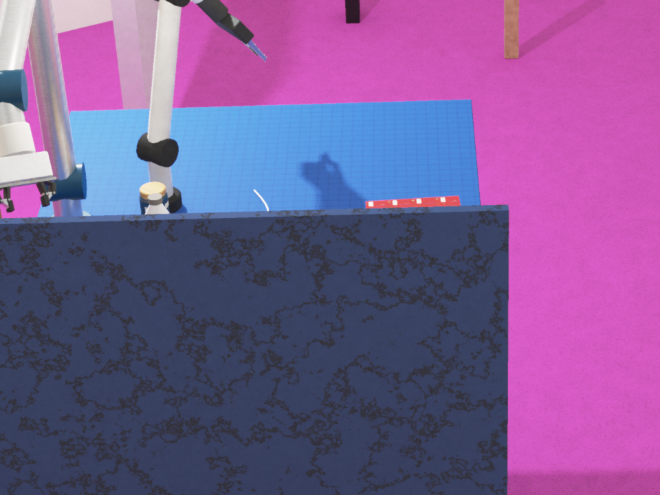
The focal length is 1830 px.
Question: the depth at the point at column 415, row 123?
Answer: 443 centimetres

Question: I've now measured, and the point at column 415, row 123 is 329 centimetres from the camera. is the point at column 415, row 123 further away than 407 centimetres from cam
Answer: nope

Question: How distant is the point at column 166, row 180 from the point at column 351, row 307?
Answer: 75 centimetres

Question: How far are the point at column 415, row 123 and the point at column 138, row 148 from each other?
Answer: 55 centimetres

